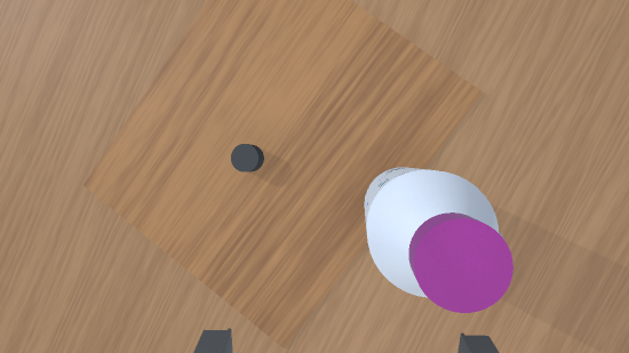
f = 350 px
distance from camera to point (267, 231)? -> 28.6 centimetres
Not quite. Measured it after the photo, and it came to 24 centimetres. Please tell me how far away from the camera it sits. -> 24 centimetres
